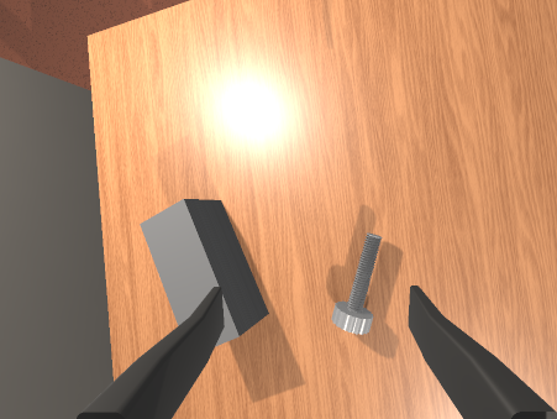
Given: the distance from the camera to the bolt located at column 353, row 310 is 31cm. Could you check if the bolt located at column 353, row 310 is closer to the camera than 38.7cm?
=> Yes.
